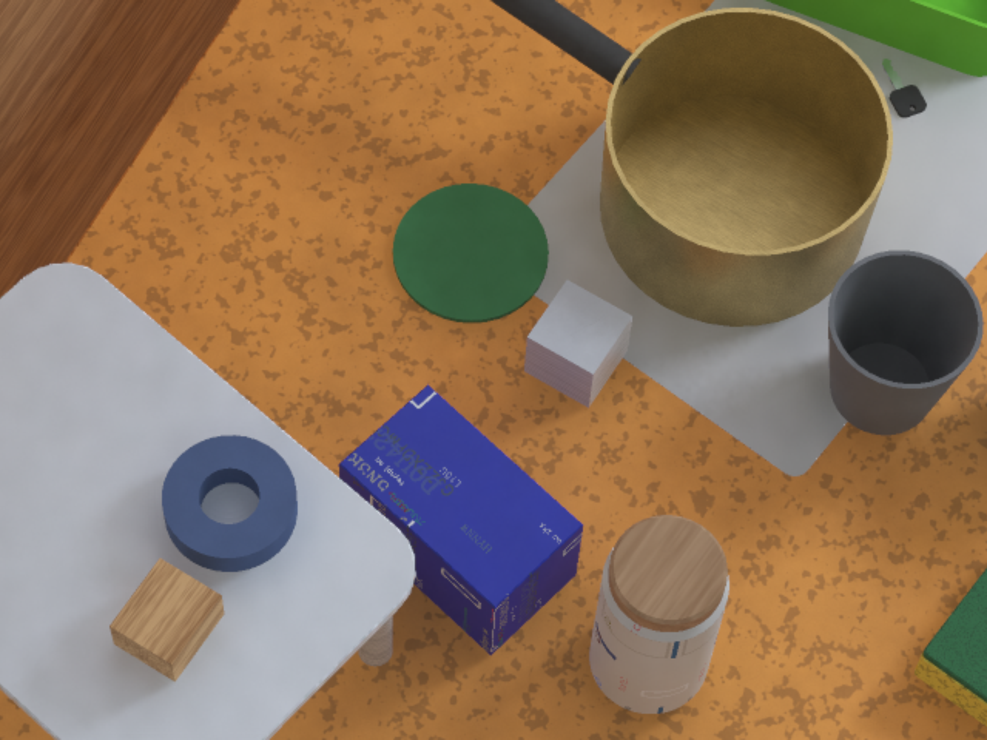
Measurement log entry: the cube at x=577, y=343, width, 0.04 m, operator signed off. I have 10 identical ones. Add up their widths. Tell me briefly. That comes to 0.4 m.
